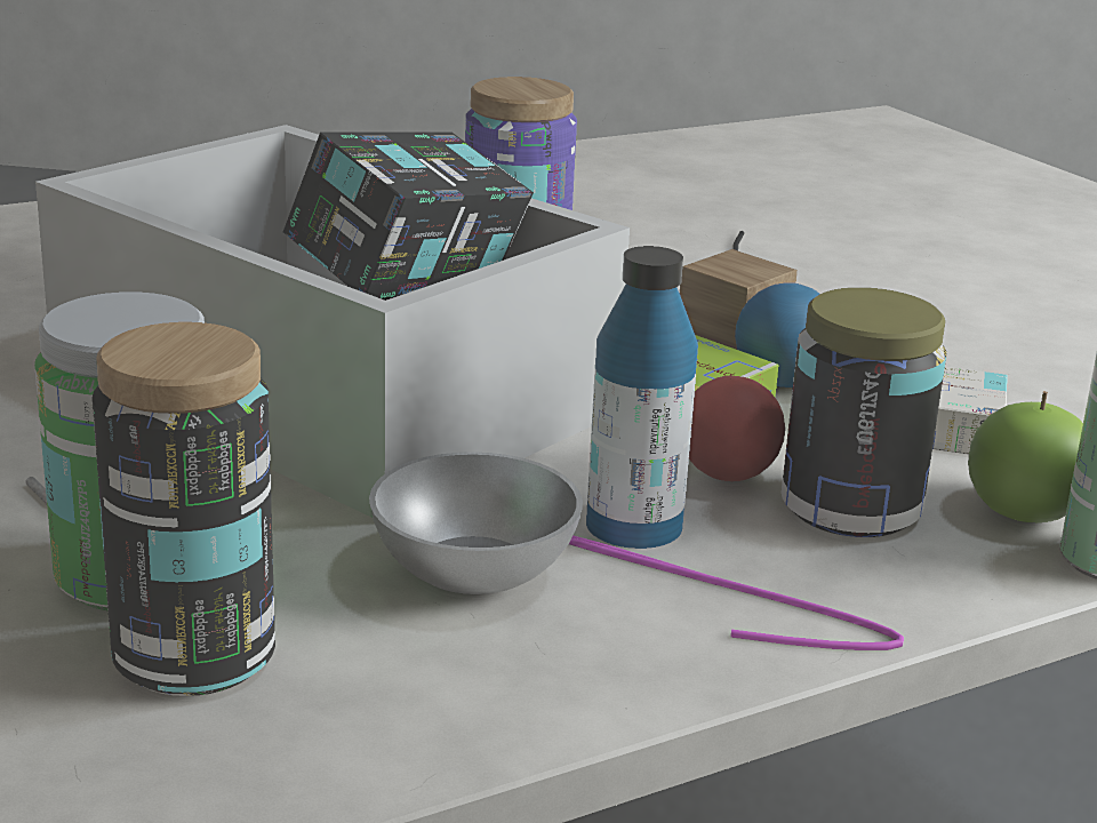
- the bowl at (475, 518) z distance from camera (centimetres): 89.2
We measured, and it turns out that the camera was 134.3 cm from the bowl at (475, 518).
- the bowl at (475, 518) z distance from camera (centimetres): 134.3
